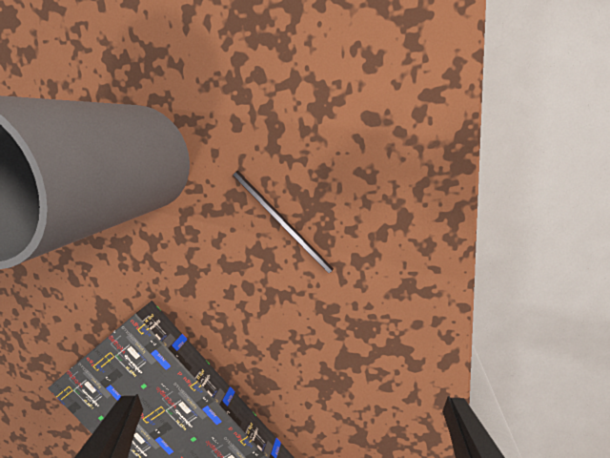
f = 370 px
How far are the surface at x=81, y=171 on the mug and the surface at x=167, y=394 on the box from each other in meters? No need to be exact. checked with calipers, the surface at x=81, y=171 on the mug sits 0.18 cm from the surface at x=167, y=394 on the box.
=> That 0.18 cm doesn't fit this picture. I'd estimate 0.18 m.
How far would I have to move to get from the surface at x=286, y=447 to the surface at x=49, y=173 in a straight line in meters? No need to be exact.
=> It comes to 0.25 m.
